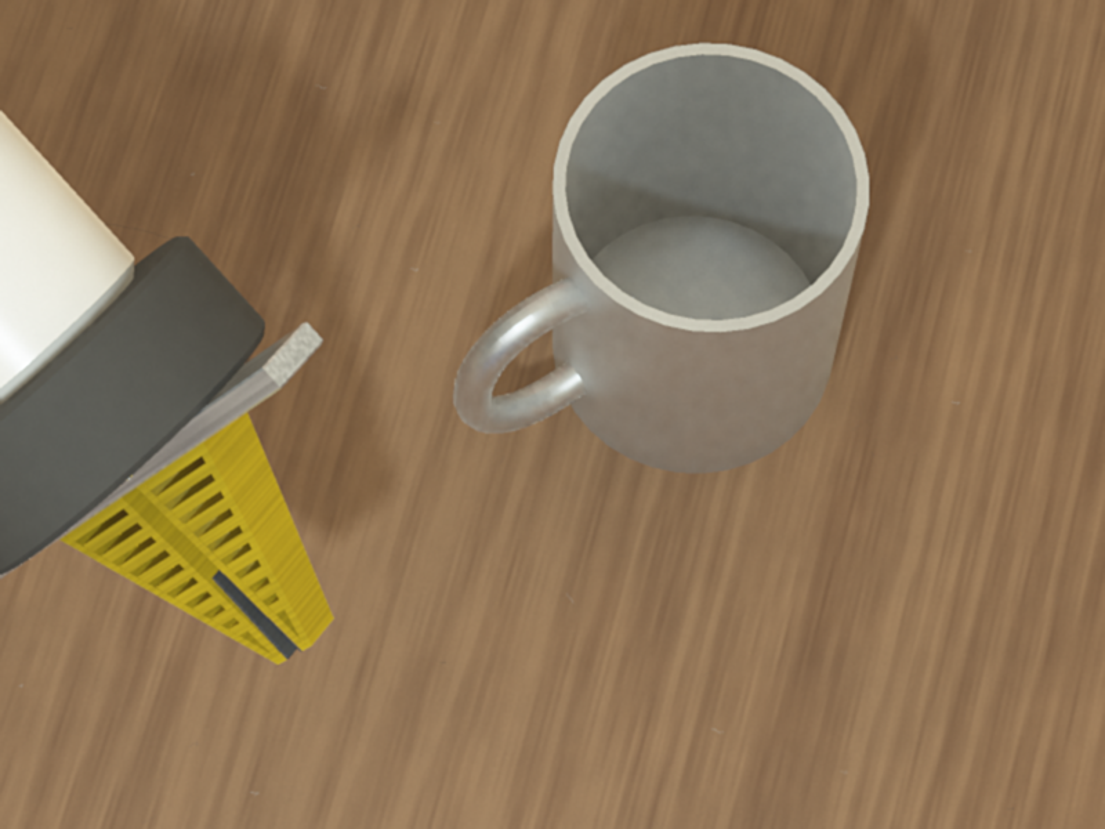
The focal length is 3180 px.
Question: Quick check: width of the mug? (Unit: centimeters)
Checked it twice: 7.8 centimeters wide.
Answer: 7.8 centimeters.

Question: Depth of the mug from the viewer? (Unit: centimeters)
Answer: About 88.8 centimeters.

